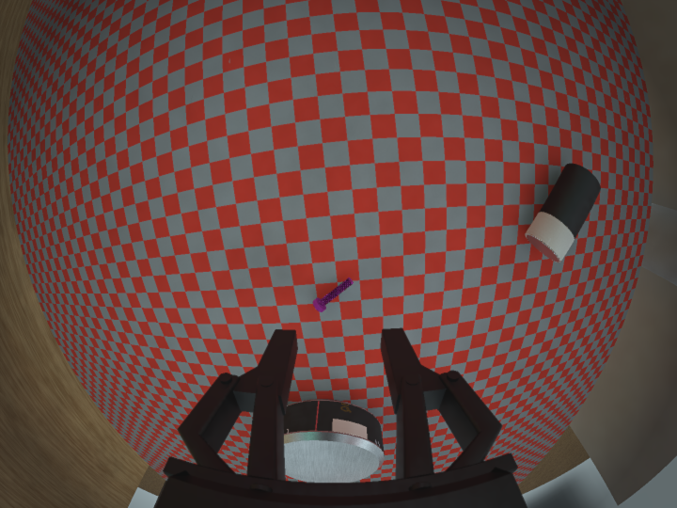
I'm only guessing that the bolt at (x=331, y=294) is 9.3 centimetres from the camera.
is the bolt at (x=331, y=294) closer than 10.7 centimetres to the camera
no

